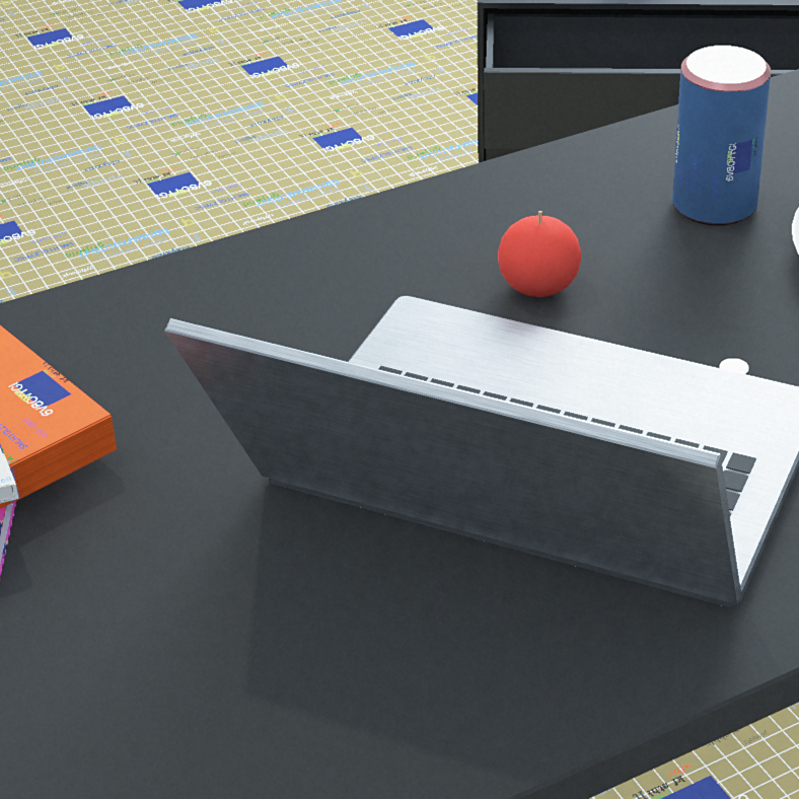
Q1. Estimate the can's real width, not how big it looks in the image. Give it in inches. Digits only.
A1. 2.5

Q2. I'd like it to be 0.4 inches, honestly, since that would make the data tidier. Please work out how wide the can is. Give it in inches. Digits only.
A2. 2.5

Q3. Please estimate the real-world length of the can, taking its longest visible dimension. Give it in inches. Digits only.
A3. 5.2

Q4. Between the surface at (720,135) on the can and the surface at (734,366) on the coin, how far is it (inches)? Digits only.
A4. 7.7

